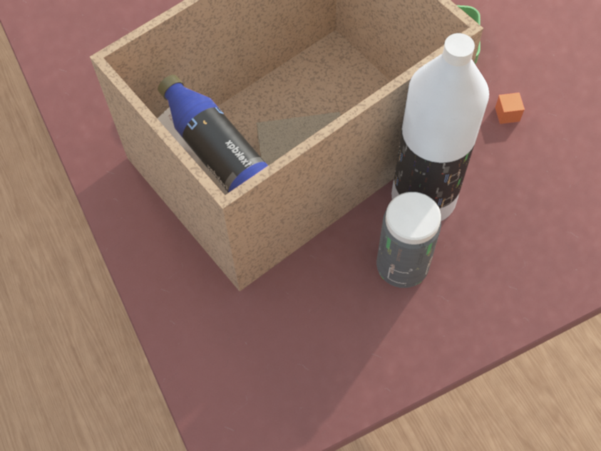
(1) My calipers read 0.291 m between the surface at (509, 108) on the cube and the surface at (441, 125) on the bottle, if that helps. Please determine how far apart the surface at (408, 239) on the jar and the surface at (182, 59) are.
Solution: Straight-line distance, the surface at (408, 239) on the jar to the surface at (182, 59): 0.375 m.
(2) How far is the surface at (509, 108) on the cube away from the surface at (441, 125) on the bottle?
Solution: In the real scene, the surface at (509, 108) on the cube and the surface at (441, 125) on the bottle are separated by 0.291 m, point to point.
